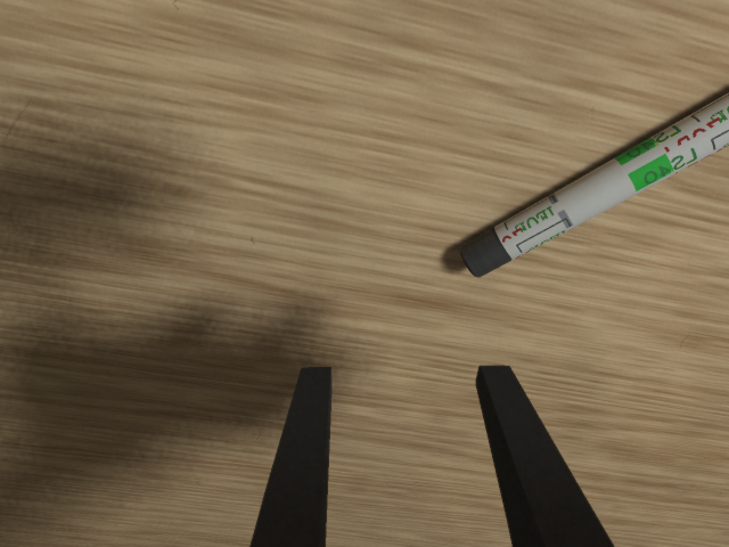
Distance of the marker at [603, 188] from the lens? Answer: Approximately 0.13m.
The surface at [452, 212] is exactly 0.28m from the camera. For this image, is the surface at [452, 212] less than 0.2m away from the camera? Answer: No.
